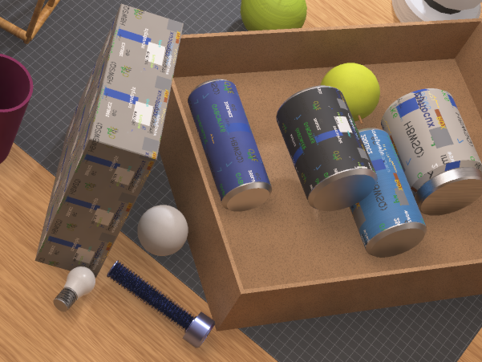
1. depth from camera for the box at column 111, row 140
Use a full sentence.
The distance from the camera to the box at column 111, row 140 is 1.42 m.
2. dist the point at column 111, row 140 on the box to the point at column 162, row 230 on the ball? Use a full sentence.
Between the point at column 111, row 140 on the box and the point at column 162, row 230 on the ball, the distance is 0.19 m.
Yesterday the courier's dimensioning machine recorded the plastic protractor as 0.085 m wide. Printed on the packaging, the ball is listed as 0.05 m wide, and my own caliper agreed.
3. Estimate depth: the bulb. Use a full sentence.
In camera coordinates, the bulb has a depth of 1.6 m.
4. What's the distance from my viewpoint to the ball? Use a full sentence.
Seen from the camera, the ball lies at a depth of 1.65 m.
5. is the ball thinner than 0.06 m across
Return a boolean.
True
